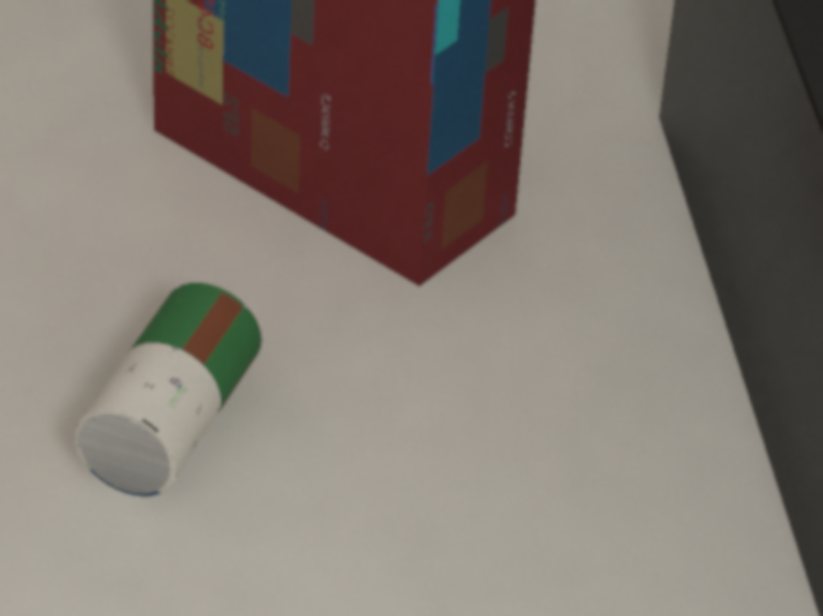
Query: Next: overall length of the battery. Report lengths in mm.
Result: 55
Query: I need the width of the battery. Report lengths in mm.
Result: 25
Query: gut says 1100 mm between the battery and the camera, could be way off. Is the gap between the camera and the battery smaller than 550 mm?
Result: No.
